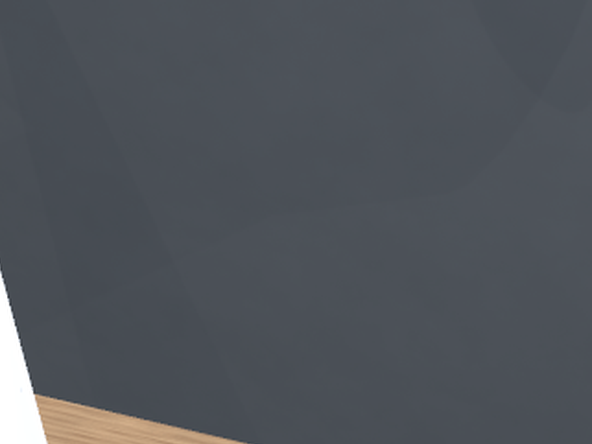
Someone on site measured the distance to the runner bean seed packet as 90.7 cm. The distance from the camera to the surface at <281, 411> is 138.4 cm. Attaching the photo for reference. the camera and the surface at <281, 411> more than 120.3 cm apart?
yes
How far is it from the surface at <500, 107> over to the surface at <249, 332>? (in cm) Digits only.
39.1
